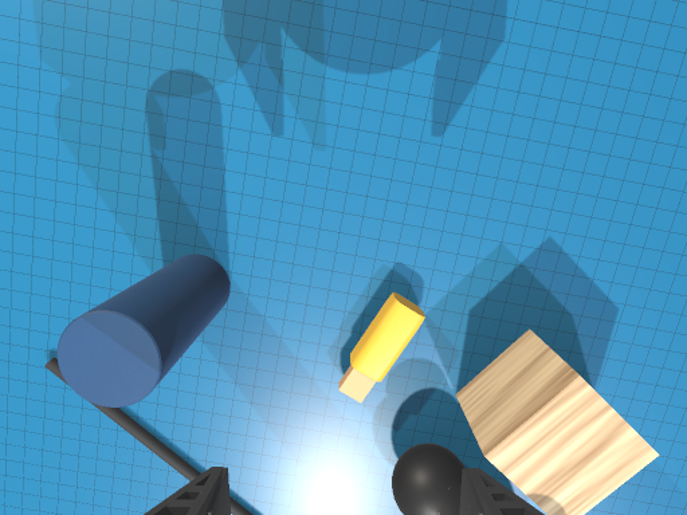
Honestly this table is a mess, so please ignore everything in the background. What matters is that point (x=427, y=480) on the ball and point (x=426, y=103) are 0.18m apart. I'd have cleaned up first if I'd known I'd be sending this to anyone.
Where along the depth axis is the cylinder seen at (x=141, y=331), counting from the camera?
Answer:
0.144m.
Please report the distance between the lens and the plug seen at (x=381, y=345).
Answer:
0.221m.
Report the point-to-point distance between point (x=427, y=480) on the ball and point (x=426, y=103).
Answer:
0.18m.
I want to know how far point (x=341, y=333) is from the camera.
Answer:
0.239m.
